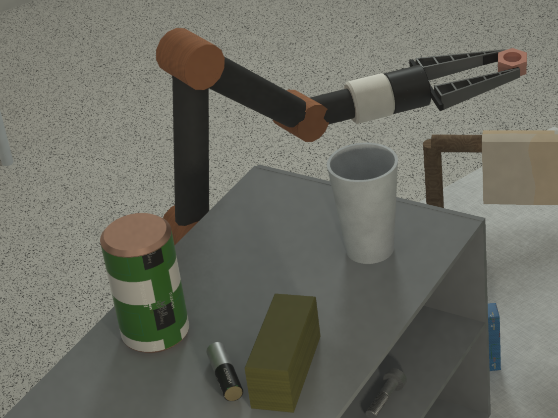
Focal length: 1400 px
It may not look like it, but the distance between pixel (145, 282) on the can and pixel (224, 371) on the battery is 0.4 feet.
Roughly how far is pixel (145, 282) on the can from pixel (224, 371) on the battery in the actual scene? 0.4 feet.
